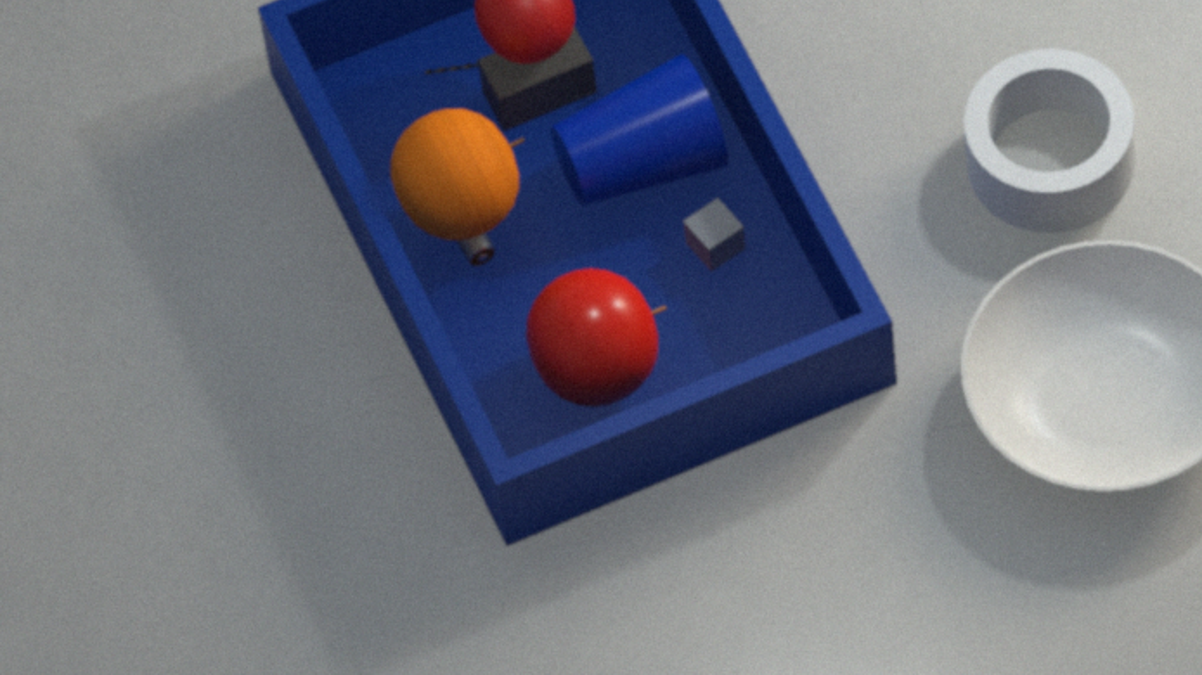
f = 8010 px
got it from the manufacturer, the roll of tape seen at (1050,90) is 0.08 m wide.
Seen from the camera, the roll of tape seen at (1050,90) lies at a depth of 3.85 m.
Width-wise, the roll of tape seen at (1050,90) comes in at 0.08 m.
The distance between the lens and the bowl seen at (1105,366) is 3.78 m.
